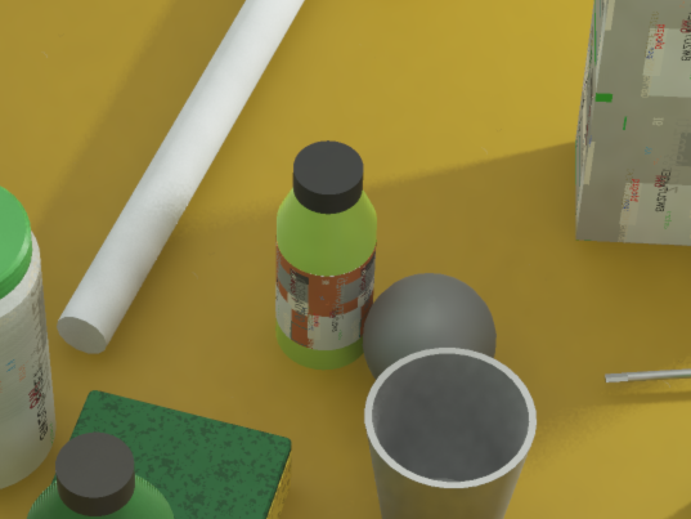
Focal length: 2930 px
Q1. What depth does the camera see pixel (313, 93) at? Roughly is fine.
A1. 56 in.

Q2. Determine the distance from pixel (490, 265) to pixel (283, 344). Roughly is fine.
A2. Straight line: 4 in.

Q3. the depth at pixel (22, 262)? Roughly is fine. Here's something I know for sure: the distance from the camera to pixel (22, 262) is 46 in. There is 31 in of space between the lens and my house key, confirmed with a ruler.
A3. It's 46 in away.

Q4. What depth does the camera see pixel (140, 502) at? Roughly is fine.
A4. Depth: 44 in.

